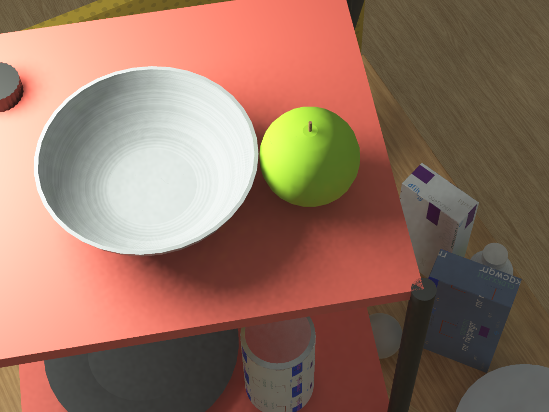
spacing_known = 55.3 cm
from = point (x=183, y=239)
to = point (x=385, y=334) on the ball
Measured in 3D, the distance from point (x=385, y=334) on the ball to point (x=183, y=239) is 55.3 cm.
